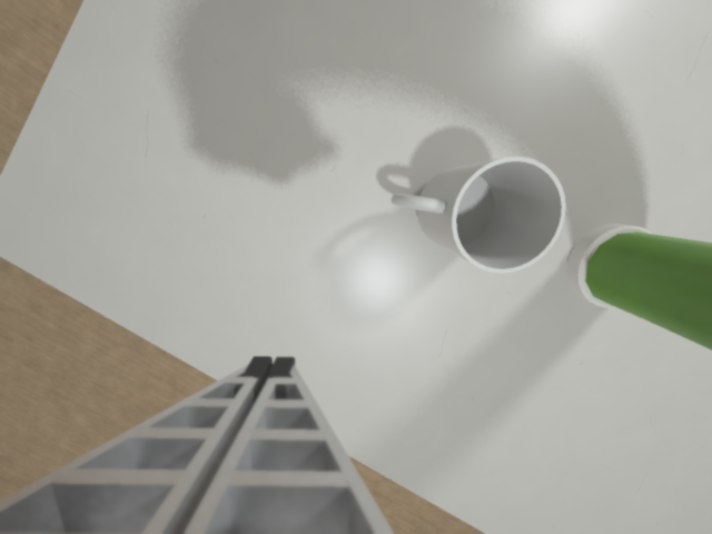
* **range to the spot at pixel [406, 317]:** 0.34 metres
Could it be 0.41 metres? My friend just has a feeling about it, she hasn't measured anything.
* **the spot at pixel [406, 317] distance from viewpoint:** 0.34 metres
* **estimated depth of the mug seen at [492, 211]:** 0.31 metres
